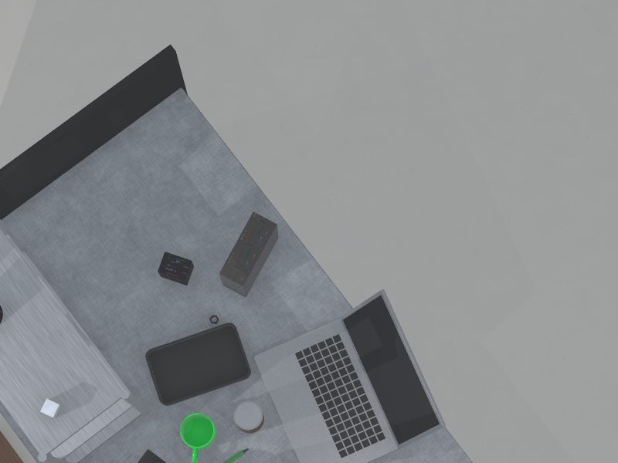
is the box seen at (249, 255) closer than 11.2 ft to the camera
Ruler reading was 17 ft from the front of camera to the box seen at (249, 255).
No.
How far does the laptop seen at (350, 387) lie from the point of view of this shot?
About 17.5 ft.
